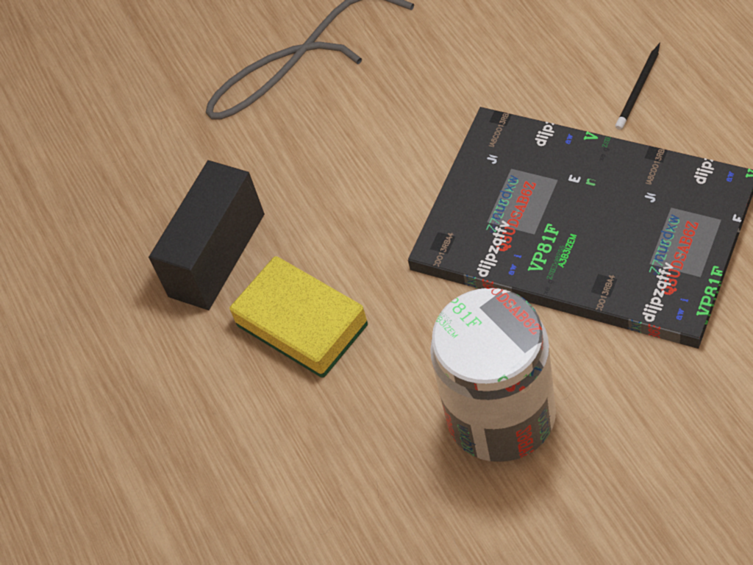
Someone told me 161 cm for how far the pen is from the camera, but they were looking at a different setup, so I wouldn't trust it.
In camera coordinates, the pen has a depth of 131 cm.
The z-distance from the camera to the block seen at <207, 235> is 123 cm.
